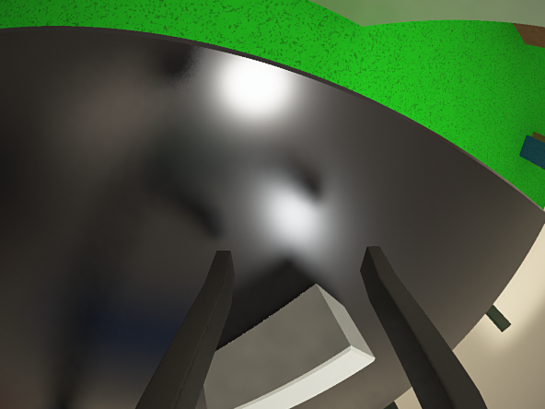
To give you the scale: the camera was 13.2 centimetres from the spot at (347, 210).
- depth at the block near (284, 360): 12.8 centimetres
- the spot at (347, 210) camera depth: 13.2 centimetres
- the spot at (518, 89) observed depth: 129 centimetres
